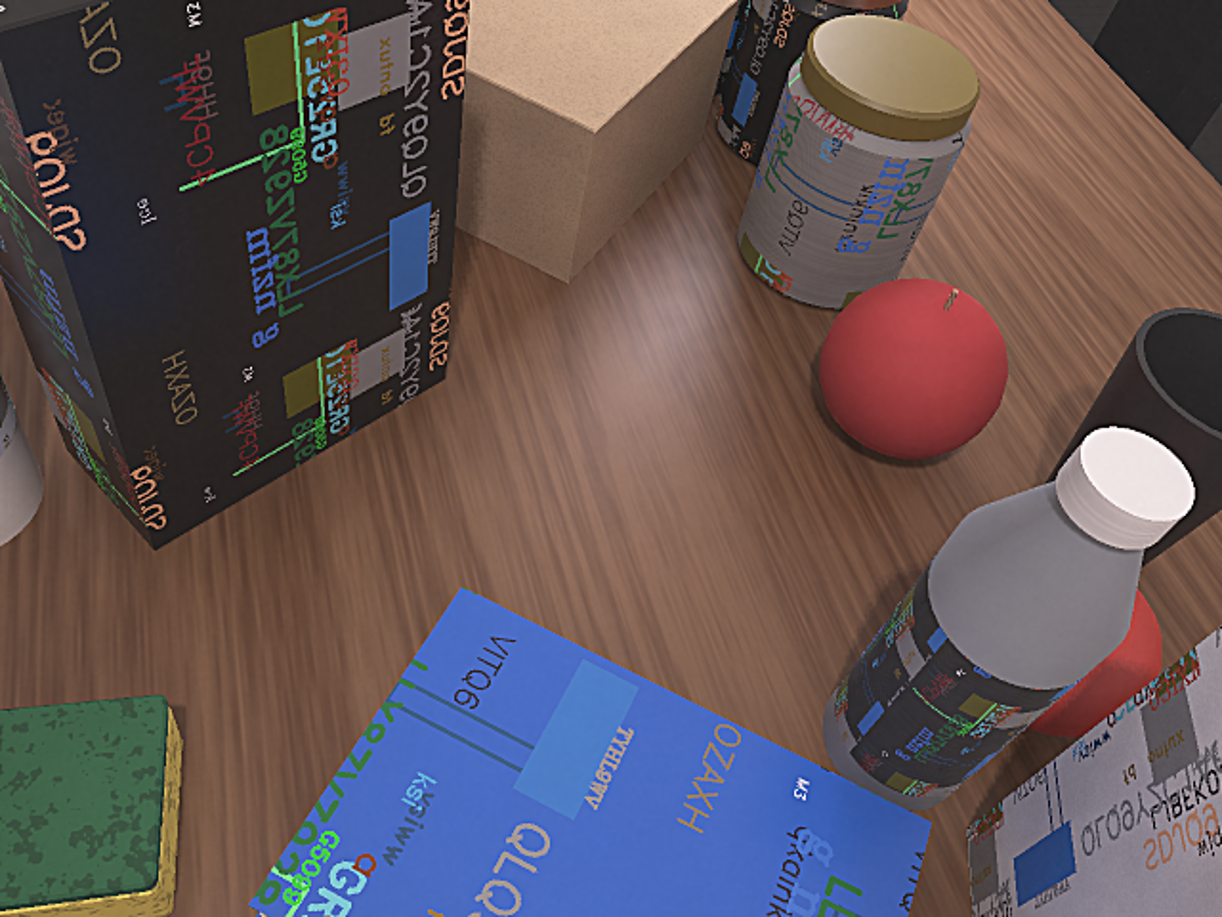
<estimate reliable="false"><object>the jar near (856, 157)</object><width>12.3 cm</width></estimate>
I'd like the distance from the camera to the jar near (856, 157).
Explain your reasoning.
Physical size ≈ 8.3 cm
Edge pixels: (771, 134), (939, 191)
Size in the image = √((939 - 771)² + (191 - 134)²) = 177 px
Focal length ≈ 1060 px
Distance from the camera = focal length · physical size / size in the image = 1060 · 8.3 / 177 = 49.7 cm
